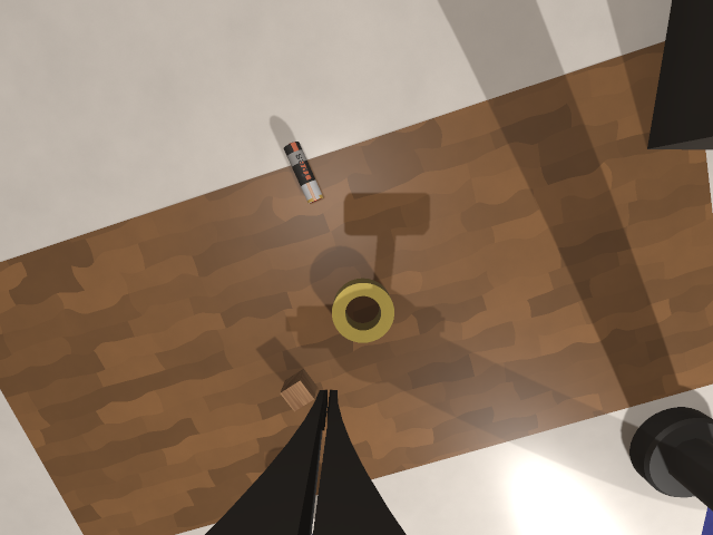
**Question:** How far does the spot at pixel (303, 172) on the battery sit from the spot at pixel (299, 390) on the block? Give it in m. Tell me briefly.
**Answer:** About 0.194 m.

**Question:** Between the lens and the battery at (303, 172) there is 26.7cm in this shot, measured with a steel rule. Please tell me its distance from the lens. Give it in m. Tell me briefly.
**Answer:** It's 0.267 m away.

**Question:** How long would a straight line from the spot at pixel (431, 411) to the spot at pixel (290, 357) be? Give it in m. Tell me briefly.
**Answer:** Straight line: 0.149 m.

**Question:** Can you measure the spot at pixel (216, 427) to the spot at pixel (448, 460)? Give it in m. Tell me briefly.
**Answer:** I get 0.235 m.

